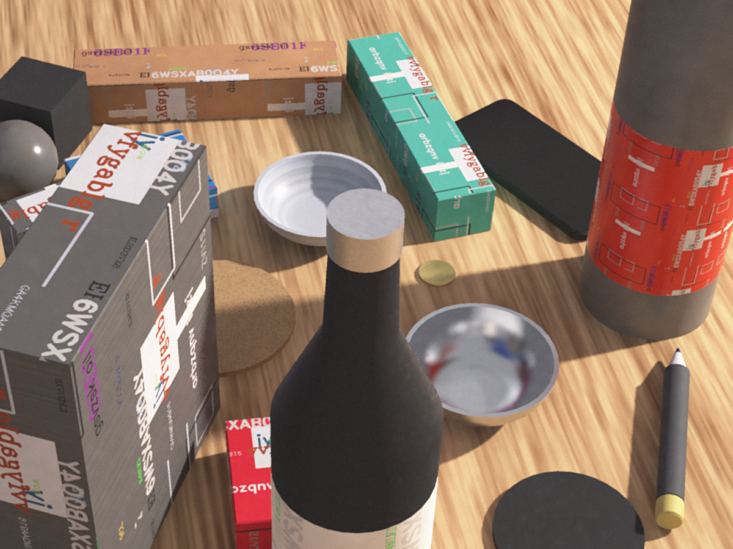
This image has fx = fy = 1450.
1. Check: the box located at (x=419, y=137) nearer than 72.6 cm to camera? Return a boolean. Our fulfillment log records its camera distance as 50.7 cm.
true
